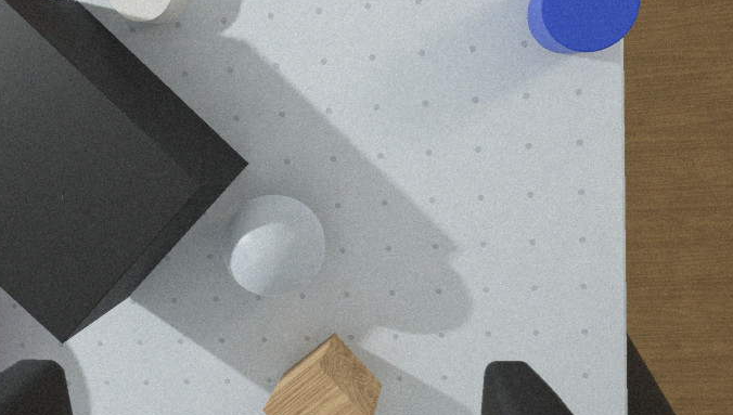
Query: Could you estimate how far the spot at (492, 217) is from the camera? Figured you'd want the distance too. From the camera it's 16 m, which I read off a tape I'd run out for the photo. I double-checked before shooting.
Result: Roughly 15.7 inches. The 16 m figure must have the wrong number or unit.
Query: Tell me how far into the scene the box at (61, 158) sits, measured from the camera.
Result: 13.8 inches.
